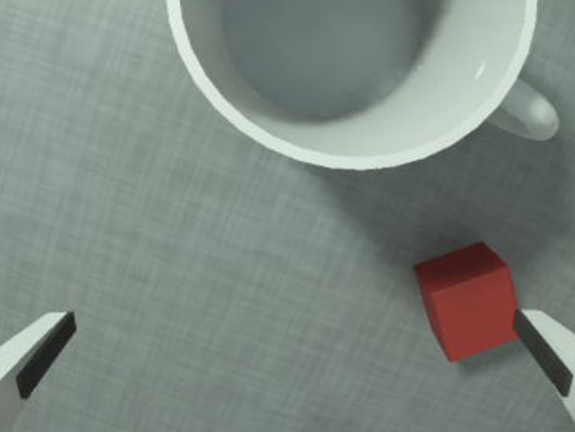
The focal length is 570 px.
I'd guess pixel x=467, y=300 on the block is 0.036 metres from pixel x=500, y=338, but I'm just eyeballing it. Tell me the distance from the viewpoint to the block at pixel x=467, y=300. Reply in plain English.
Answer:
0.228 metres.
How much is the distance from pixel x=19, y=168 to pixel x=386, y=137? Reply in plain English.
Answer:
It's about 0.176 metres.
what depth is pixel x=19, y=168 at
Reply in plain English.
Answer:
Roughly 0.245 metres from the viewpoint.
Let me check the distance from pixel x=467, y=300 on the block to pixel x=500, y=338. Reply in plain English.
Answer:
Roughly 0.026 metres.
